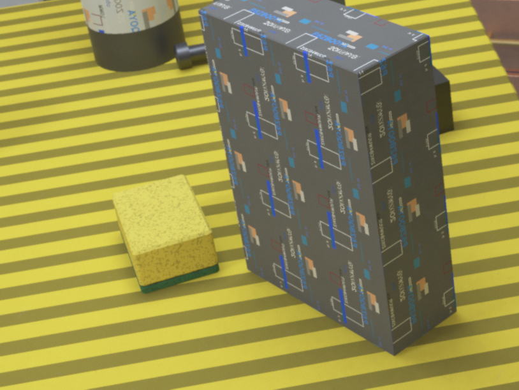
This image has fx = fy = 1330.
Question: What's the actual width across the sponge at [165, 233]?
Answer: 5.9cm

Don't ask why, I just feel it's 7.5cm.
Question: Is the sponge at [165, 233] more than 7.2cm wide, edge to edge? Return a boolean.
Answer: false

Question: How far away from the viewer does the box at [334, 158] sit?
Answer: 80.2cm

